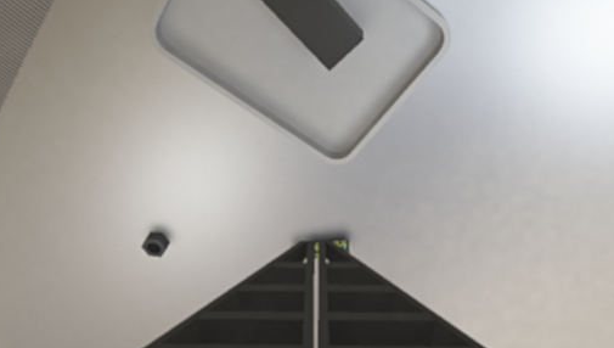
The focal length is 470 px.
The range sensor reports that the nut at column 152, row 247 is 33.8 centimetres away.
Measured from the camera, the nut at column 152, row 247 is 33.8 centimetres away.
